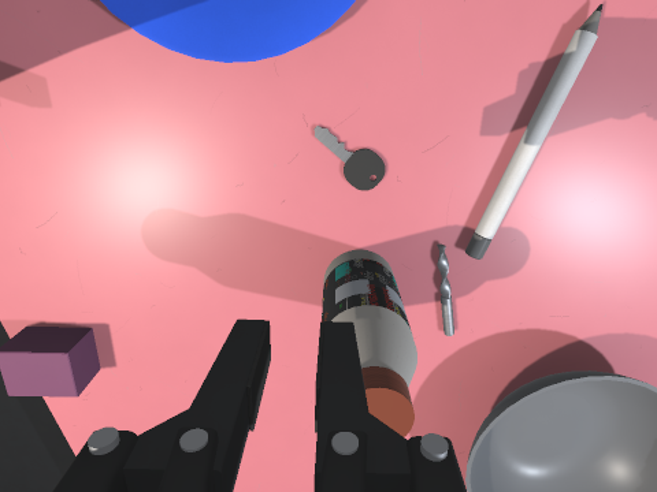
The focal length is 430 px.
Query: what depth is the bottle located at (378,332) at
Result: 0.187 metres
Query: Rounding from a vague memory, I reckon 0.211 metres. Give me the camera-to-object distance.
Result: 0.187 metres
